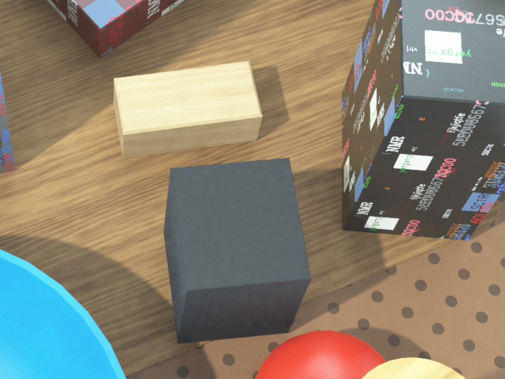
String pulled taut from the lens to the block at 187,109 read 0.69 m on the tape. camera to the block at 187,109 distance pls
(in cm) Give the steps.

Distance ~ 69.0 cm (from the question)
There's nothing to calculate: the depth is 69.0 cm.
